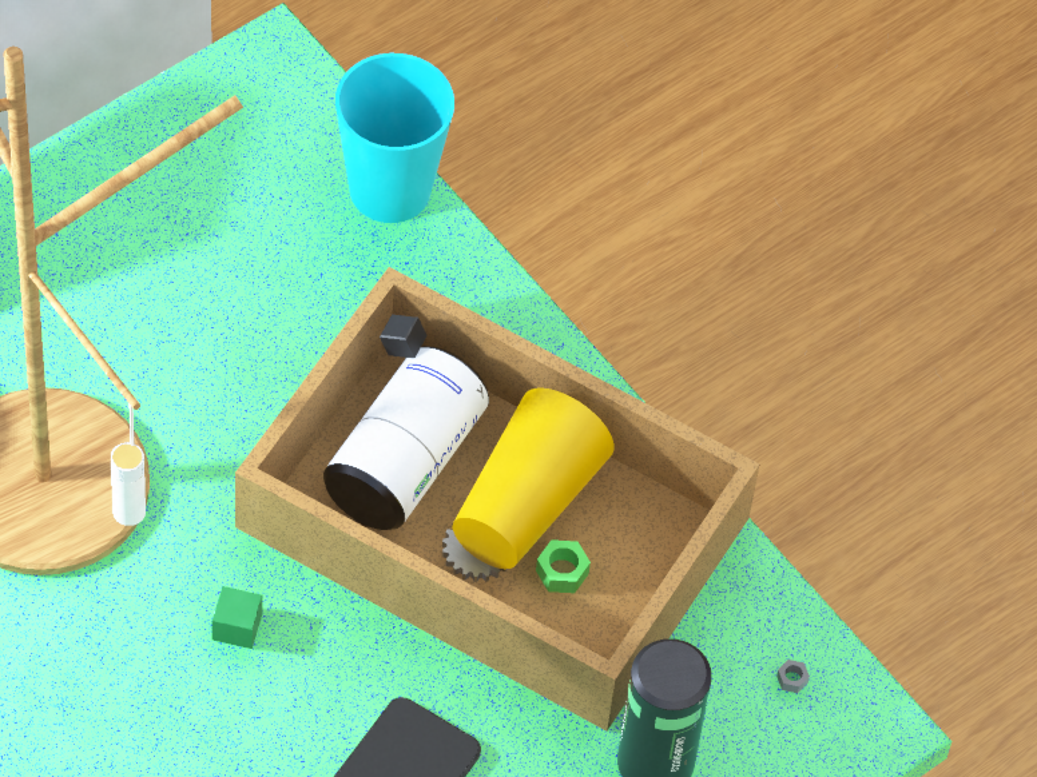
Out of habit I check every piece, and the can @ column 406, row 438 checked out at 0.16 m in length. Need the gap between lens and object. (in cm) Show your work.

True size = 16.0 cm (from the question)
Edge pixels: (350, 514), (463, 360)
Apparent size = √((463 - 350)² + (514 - 360)²) = 191 px
Focal length ≈ 4470 px
Depth = focal length · true size / apparent size = 4470 · 16.0 / 191 = 374.5 cm
